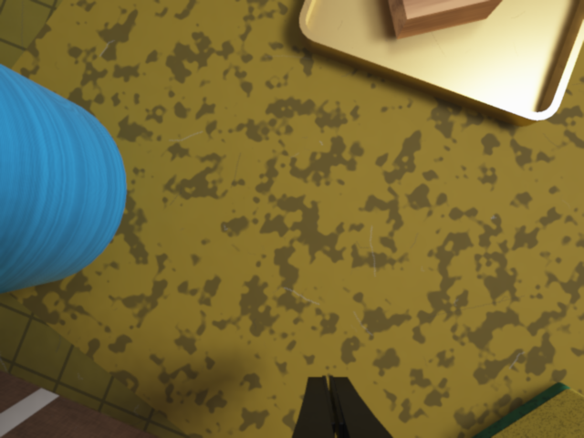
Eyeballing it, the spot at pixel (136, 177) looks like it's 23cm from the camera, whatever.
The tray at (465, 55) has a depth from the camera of 18cm.
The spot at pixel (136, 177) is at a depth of 19cm.
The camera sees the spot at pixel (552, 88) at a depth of 18cm.
